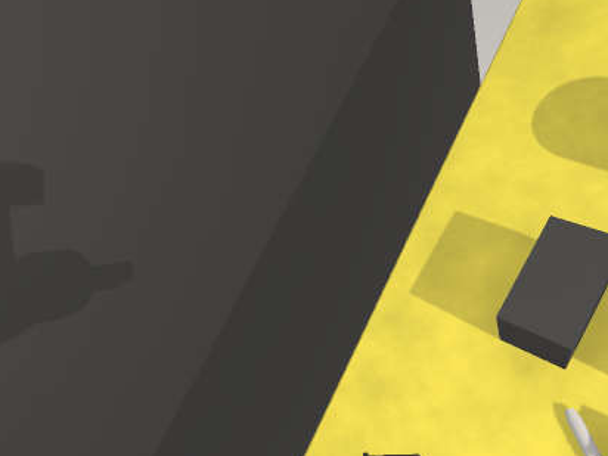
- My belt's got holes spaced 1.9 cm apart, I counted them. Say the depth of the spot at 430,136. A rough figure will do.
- 123 cm
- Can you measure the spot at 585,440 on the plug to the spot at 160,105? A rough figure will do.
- 49 cm
